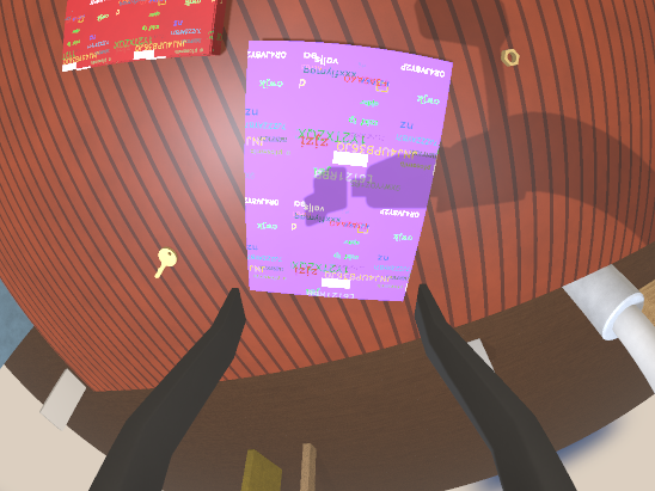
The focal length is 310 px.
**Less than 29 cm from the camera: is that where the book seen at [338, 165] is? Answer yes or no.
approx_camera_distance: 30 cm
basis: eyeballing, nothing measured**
Yes.

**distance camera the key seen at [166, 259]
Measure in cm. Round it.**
Close to 28 cm.

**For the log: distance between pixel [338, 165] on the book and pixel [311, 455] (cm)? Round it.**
roughly 248 cm

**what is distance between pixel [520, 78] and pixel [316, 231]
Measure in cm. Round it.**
Just about 21 cm.

